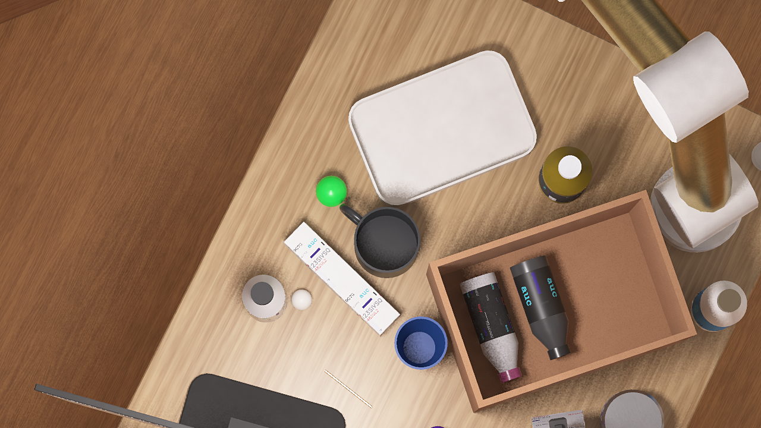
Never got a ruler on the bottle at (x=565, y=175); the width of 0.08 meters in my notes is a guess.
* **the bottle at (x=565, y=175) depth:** 3.29 meters
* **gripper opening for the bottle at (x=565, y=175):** 0.07 meters
